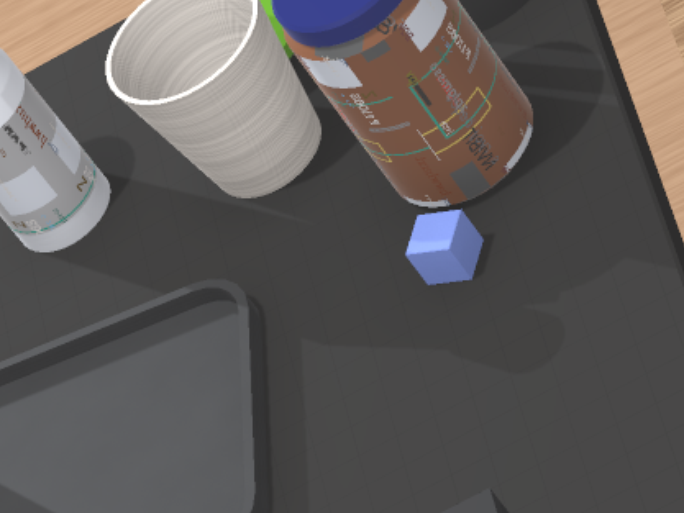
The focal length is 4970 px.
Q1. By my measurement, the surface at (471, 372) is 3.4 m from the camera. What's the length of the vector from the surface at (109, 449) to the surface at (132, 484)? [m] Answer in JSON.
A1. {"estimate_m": 0.05}

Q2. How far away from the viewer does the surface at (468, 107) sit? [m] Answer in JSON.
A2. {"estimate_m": 3.46}

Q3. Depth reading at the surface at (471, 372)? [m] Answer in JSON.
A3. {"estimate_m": 3.4}

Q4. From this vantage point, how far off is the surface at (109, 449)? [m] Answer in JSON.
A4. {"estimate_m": 3.52}

